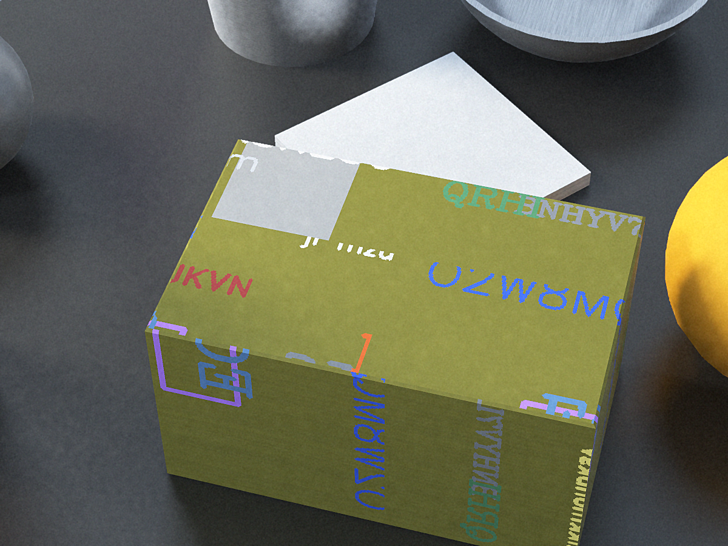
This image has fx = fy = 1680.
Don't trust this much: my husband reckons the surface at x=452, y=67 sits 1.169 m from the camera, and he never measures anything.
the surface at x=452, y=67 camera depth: 0.609 m
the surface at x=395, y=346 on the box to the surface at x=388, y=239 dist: 0.039 m
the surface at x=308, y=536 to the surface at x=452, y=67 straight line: 0.204 m
